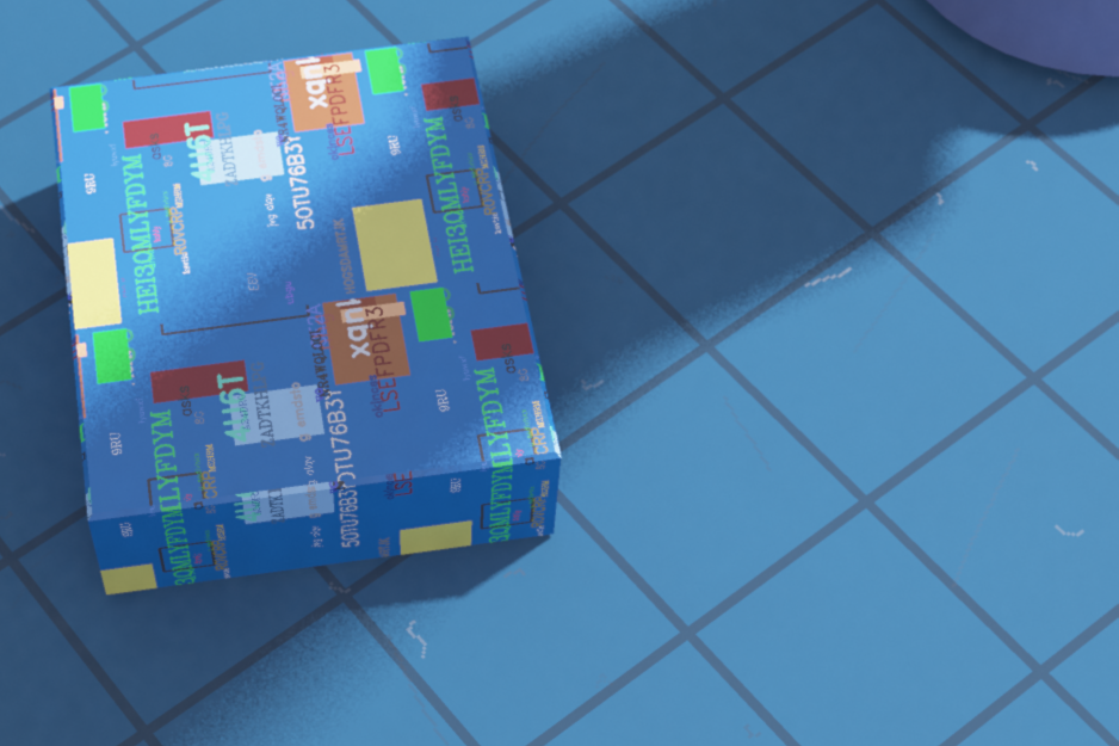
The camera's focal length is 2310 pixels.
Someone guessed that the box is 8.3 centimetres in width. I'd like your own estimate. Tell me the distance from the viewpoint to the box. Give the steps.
Actual size ~ 7.5 cm
Endpoints: (71, 342), (522, 285)
Size in pixels = sqrt((522 - 71)**2 + (342 - 285)**2) = 455 px
Depth = focal length * actual size / size in pixels = 2310 * 7.5 / 455 = 38.1 cm
